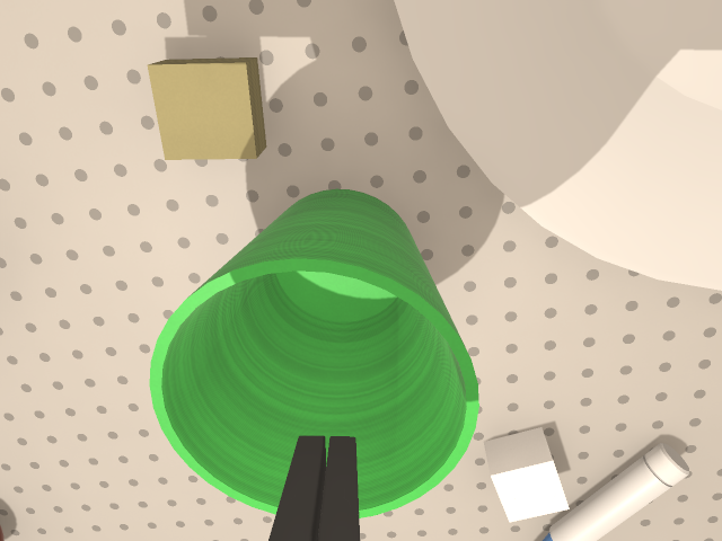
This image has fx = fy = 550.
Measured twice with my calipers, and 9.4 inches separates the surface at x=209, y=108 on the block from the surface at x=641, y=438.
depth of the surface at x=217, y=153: 7.6 inches
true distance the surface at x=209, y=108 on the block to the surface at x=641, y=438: 9.4 inches
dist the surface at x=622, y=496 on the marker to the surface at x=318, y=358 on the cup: 6.4 inches
